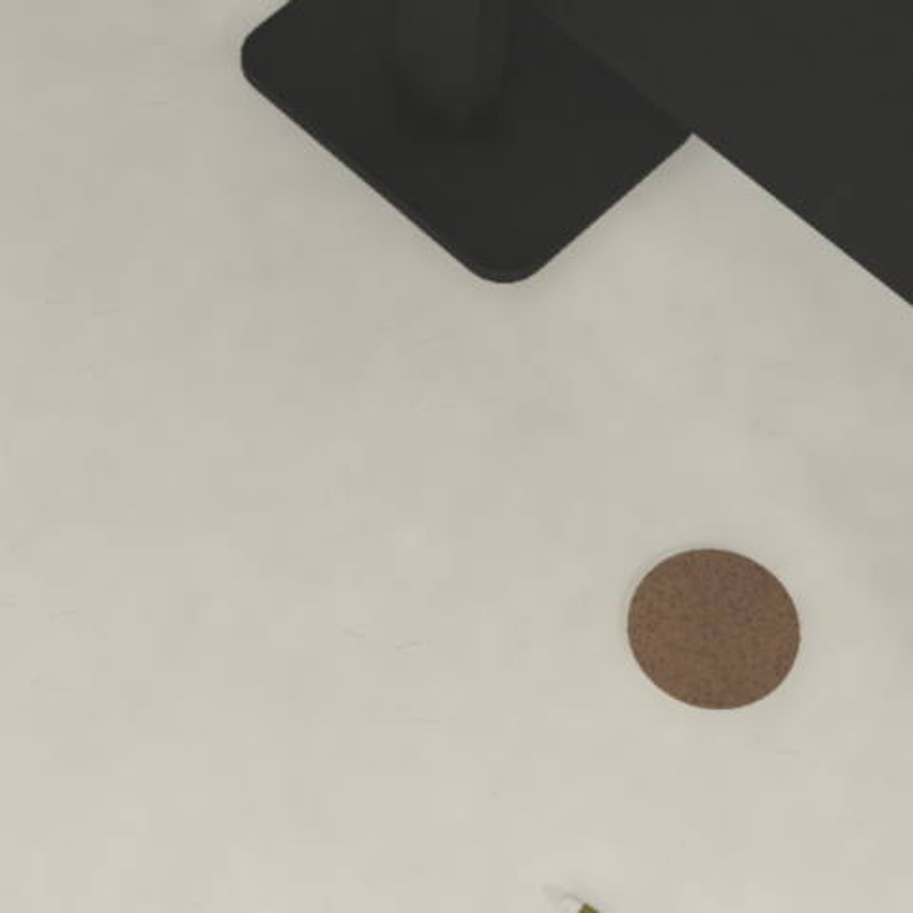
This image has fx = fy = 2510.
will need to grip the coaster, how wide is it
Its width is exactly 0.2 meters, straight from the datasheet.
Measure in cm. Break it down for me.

Actual span ≈ 20.0 cm (given)
Answer: 20.0 cm
